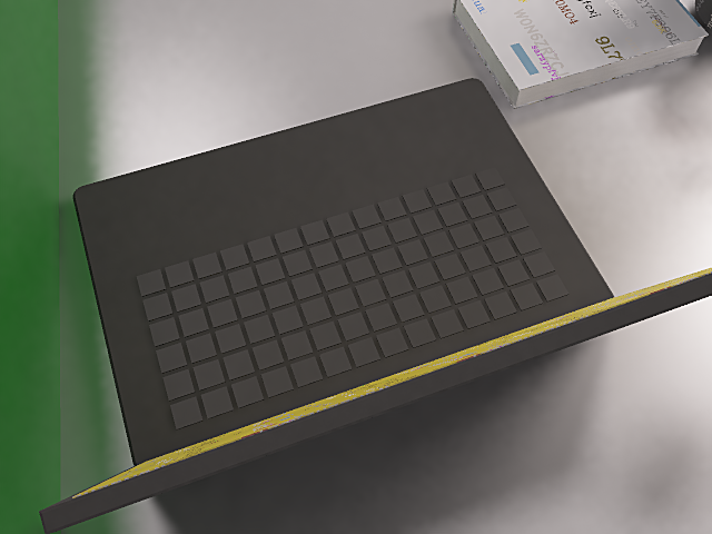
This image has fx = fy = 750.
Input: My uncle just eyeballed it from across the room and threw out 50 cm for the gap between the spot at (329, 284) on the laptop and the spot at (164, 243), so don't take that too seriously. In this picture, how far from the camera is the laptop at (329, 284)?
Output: 49.5 cm
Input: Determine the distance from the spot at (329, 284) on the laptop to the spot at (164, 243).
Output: 11.8 cm
